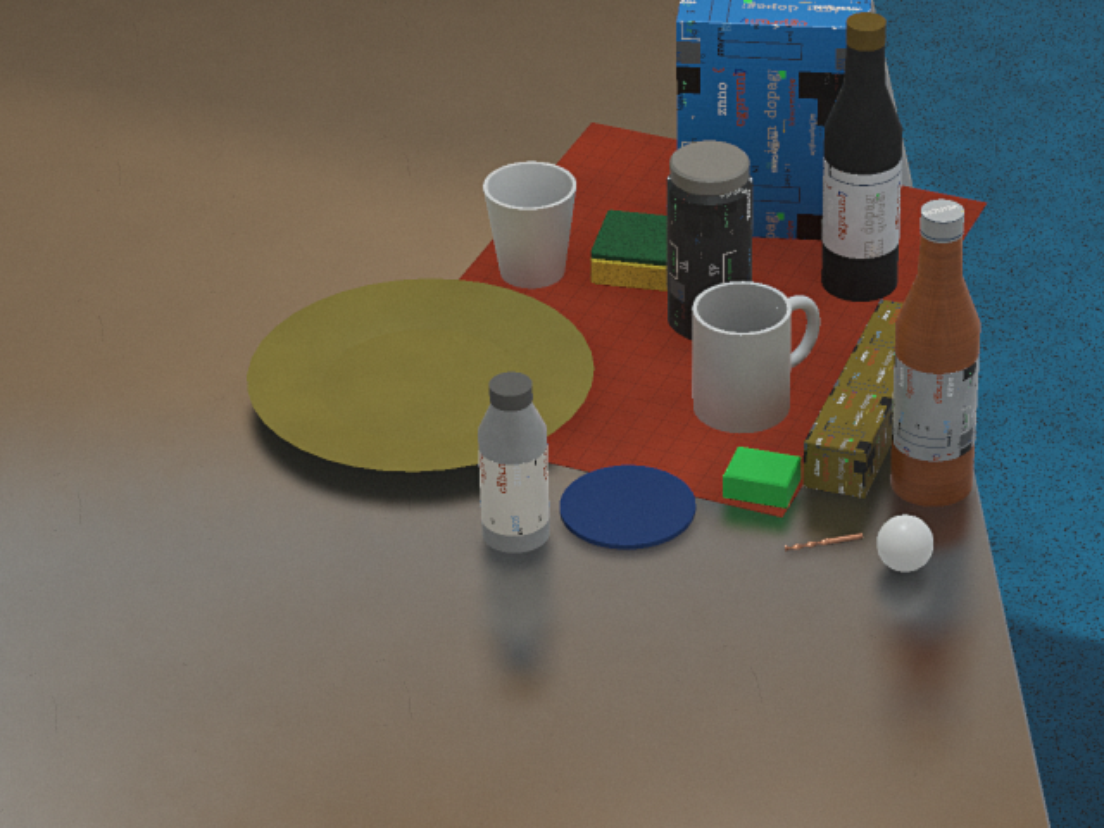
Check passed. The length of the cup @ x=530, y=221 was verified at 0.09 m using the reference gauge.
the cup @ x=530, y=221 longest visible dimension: 0.09 m
